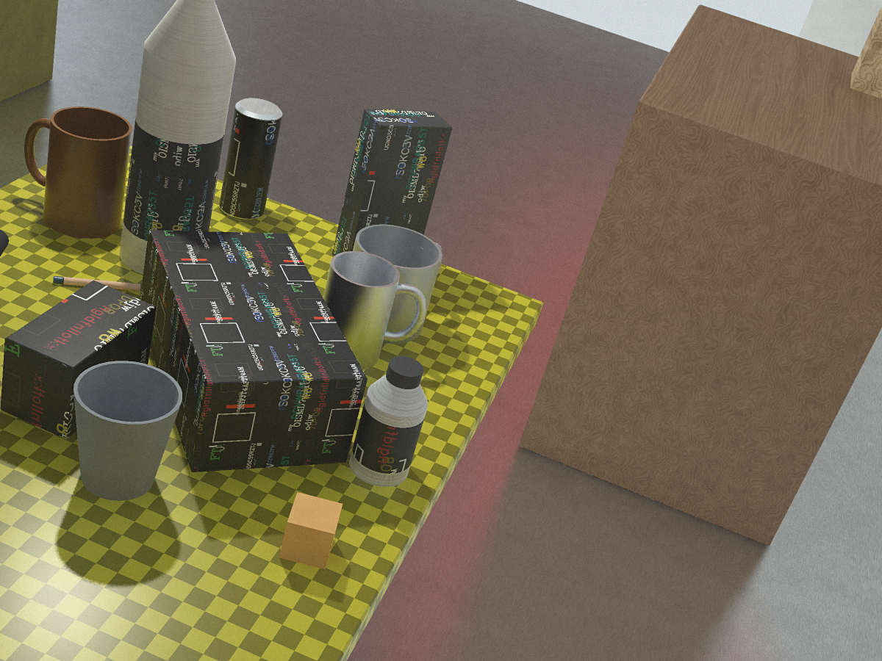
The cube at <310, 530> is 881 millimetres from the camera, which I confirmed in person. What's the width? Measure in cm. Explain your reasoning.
Depth = 88.1 cm (as stated)
Endpoints: (286, 524), (334, 536)
Apparent size = sqrt((334 - 286)^2 + (536 - 524)^2) = 49 px
Focal length ≈ 1190 px
Actual size = depth * apparent size / focal length = 88.1 * 49 / 1190 = 3.6 cm
